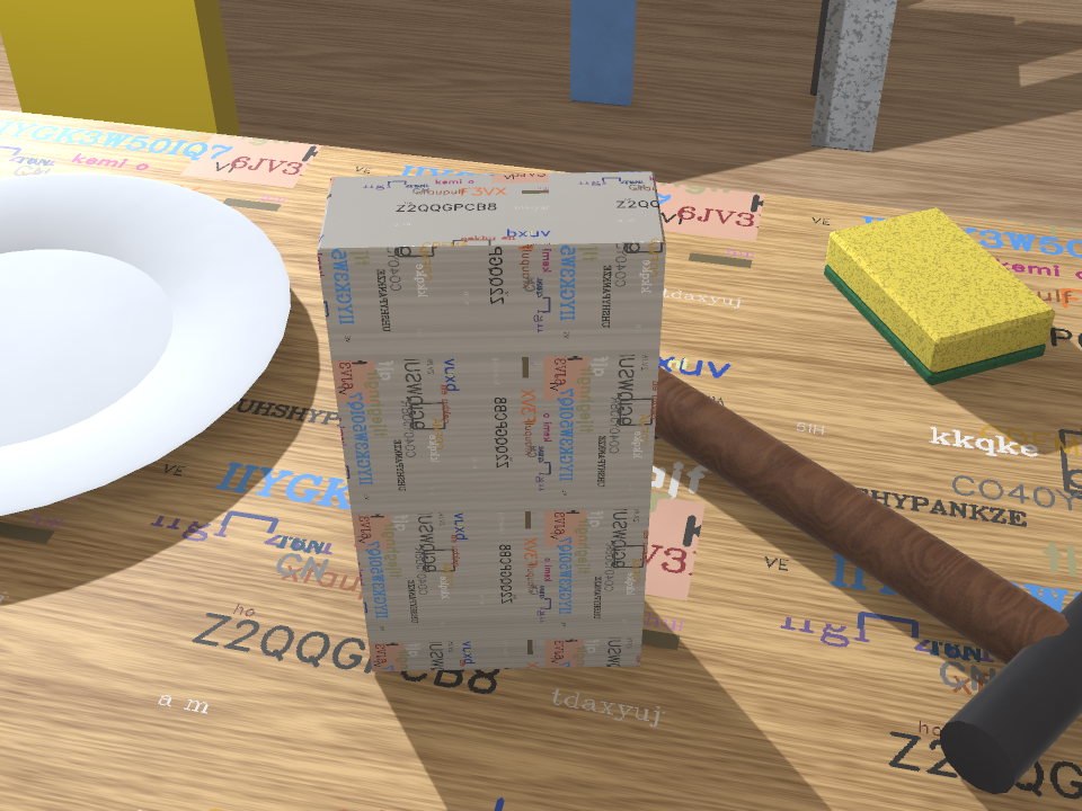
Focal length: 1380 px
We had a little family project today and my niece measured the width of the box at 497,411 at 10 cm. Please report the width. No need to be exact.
10 cm
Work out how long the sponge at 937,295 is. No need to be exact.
11 cm
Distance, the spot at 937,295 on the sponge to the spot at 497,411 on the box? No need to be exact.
30 cm
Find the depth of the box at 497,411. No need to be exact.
44 cm
